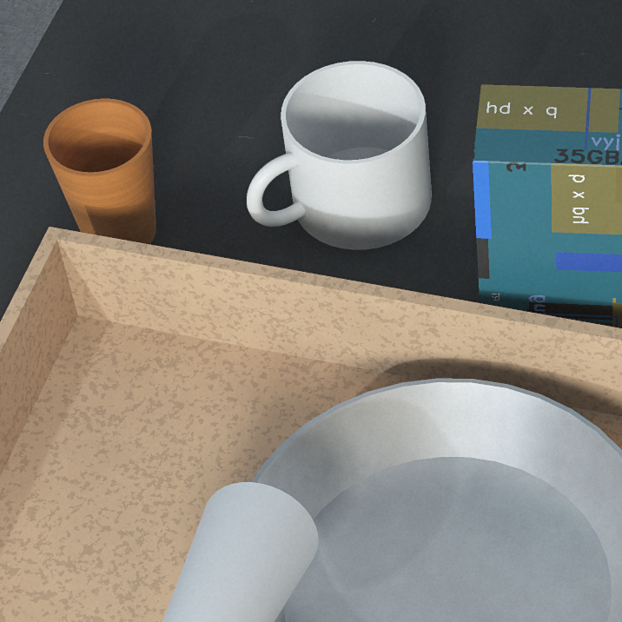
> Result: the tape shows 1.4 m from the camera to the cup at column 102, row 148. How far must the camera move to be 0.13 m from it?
1.27 m.
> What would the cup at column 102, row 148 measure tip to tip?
0.09 m.
